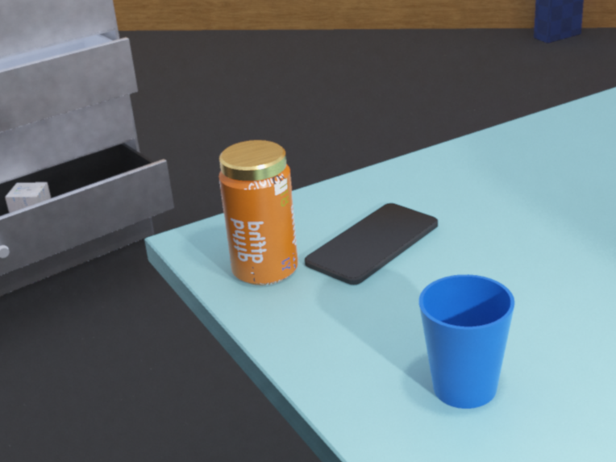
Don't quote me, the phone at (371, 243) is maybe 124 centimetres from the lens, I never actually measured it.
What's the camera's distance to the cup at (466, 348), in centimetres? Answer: Somewhere near 67.7 centimetres.
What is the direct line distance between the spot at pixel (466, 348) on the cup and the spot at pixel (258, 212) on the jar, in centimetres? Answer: 25.4 centimetres
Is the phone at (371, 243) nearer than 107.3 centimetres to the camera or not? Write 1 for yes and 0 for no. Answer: 1
